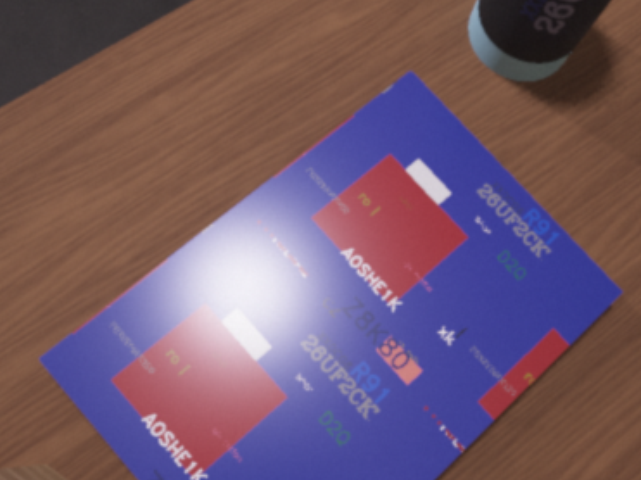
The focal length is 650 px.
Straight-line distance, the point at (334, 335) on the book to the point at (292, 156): 8.4 centimeters.
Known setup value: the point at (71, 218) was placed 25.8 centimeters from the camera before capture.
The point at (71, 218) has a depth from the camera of 25.8 centimeters.
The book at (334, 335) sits 23.7 centimeters from the camera.
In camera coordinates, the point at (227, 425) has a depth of 22.5 centimeters.
